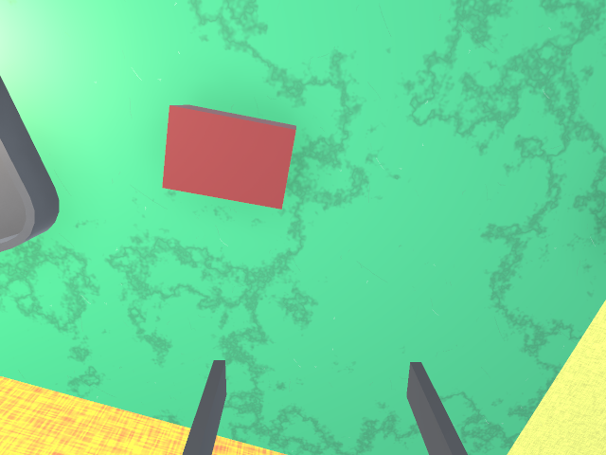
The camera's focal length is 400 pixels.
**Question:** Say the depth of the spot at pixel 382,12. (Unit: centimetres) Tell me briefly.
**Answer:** Depth: 26 cm.

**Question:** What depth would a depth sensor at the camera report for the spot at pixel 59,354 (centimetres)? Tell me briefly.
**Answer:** Somewhere near 33.2 cm.

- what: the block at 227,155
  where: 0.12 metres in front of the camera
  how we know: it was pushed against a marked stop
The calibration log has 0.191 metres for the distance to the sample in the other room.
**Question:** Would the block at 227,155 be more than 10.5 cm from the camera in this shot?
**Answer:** yes

